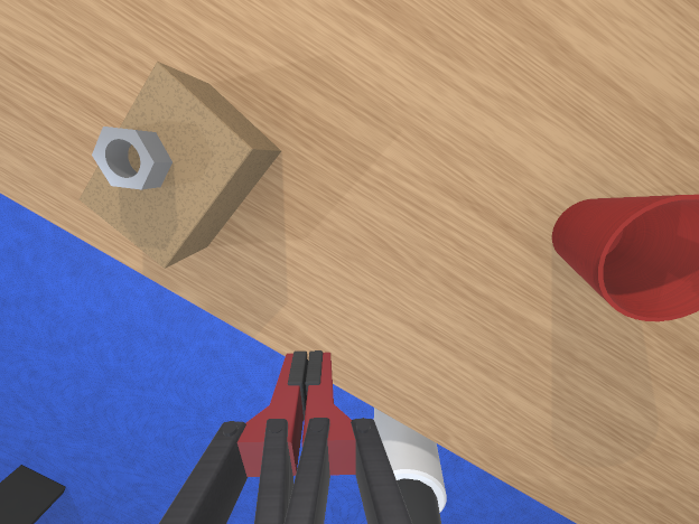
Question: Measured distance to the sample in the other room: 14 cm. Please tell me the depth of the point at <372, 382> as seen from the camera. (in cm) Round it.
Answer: about 36 cm

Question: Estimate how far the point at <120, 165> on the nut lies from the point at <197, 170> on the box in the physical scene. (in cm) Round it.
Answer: about 5 cm

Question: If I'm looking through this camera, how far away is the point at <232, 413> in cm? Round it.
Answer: about 153 cm

